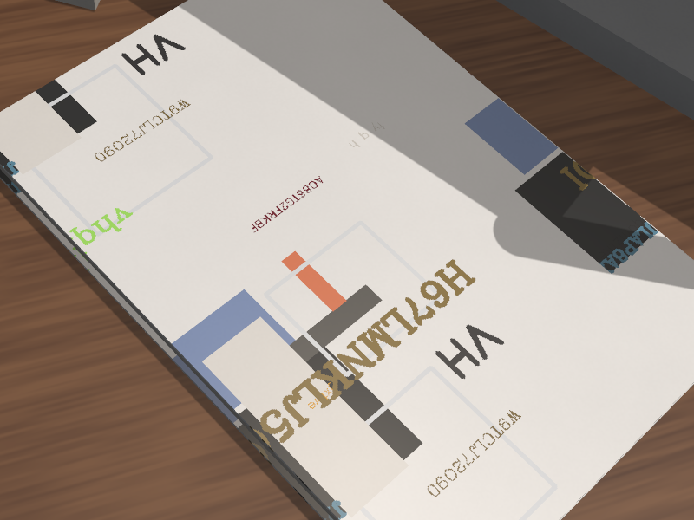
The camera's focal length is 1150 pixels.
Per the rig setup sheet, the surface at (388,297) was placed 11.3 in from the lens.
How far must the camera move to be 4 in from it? 7.3 in.
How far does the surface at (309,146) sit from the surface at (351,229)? Around 1.1 in.
